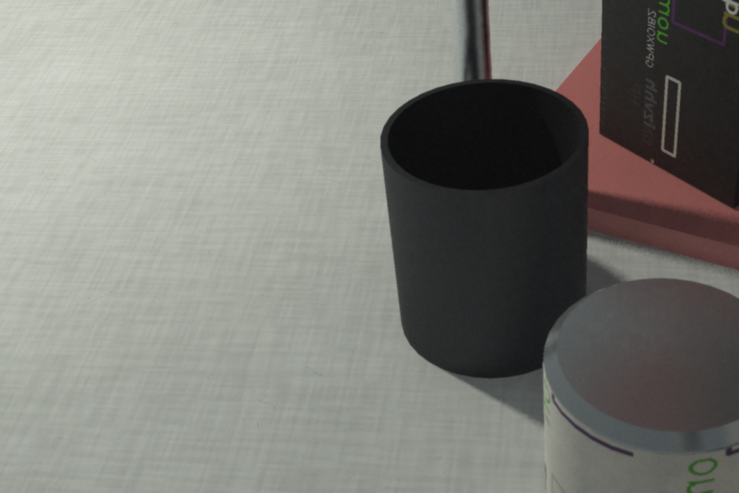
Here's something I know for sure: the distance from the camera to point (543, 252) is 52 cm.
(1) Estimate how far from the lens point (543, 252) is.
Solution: 52 cm
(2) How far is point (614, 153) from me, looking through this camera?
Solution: 67 cm
